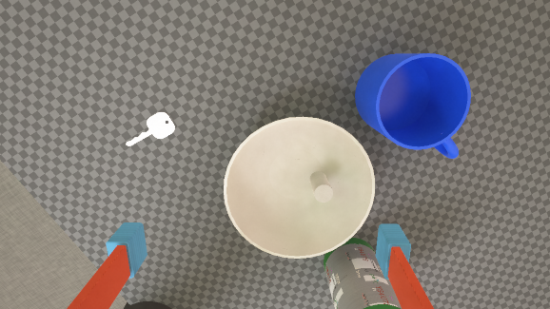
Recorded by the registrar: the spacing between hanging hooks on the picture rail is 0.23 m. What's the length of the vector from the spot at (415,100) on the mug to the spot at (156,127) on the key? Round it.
0.29 m or so.
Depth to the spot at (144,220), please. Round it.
That's 0.42 m.
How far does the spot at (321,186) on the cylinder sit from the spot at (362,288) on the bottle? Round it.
0.11 m
